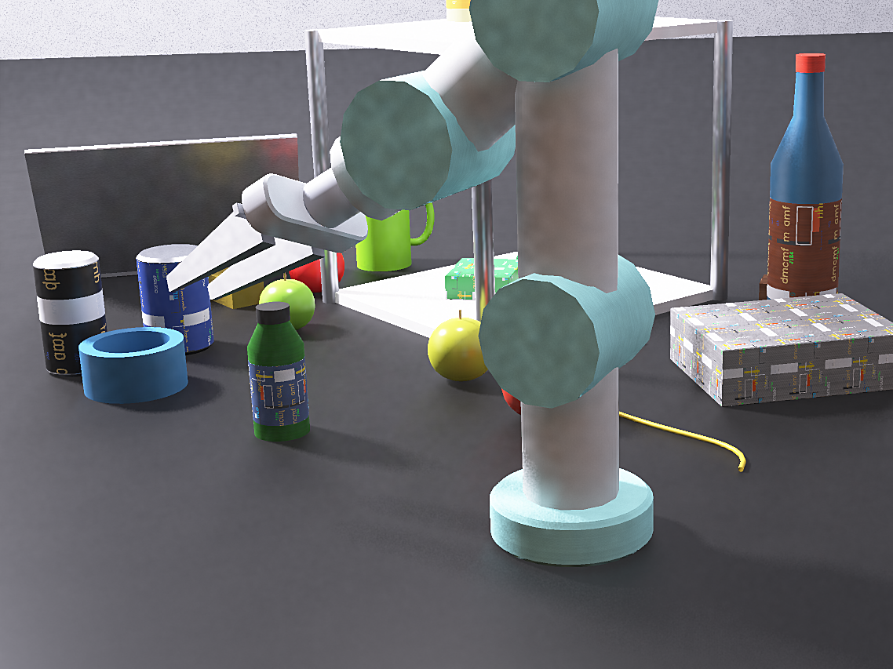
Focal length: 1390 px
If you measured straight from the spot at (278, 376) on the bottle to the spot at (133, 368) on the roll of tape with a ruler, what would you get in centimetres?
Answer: roughly 20 centimetres
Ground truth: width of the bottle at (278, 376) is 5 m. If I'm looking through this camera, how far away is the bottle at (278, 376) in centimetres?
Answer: Estimated at 124 centimetres.
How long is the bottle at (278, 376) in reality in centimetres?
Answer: Maybe 13 centimetres.
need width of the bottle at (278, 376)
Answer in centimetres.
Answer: Roughly 5 centimetres. The 5 m figure must have the wrong number or unit.
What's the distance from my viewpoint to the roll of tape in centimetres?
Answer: I'd say 137 centimetres.
